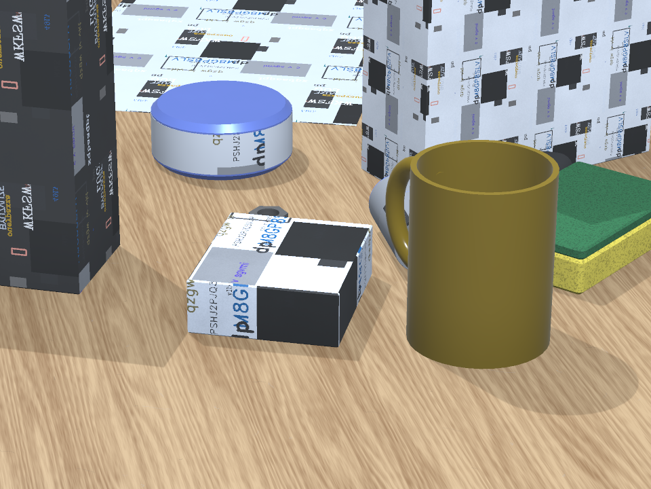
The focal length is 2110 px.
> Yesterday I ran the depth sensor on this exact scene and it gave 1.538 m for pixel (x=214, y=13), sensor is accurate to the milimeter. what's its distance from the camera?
1.538 m.
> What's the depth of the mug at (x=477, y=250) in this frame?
~0.998 m.
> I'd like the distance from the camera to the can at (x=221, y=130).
~1.228 m.
